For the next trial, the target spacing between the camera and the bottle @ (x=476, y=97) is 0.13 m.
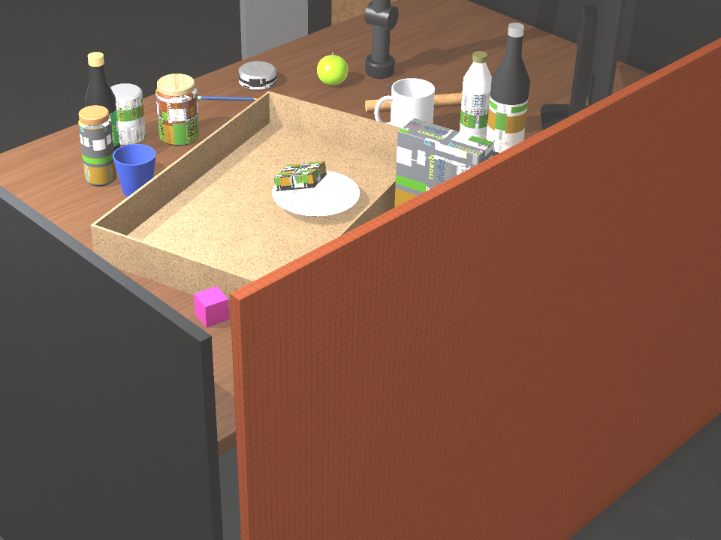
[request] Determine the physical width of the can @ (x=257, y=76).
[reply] I'd put it at 0.08 m.
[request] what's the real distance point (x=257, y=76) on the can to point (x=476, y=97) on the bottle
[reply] Just about 0.52 m.
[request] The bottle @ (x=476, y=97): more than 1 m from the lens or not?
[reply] yes
